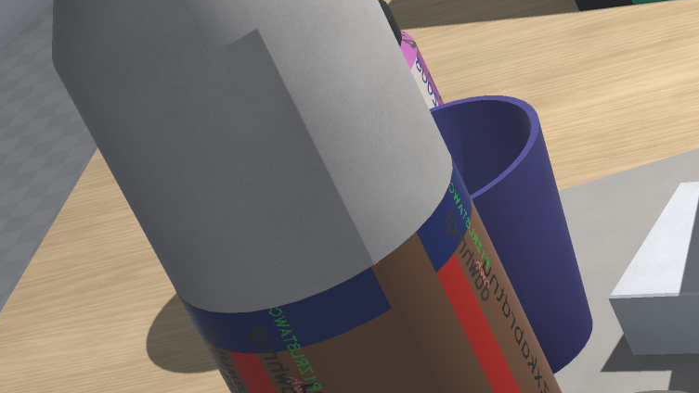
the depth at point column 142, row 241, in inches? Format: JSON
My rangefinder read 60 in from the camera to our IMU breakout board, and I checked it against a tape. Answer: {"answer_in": 43.9}
